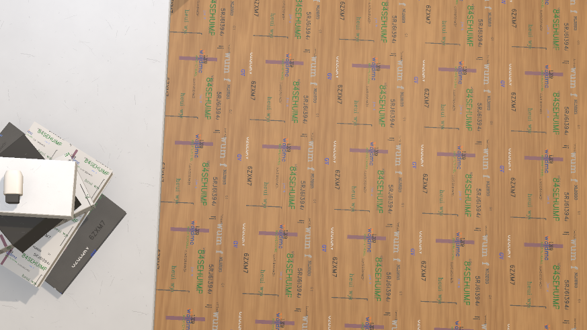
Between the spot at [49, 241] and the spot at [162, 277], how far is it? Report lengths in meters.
~0.81 m

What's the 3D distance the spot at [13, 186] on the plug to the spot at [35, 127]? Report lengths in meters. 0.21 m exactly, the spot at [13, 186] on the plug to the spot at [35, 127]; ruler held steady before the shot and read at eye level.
0.21 m

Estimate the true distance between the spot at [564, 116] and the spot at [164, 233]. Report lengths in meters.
~0.9 m

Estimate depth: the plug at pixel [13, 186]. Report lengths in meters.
~1.7 m

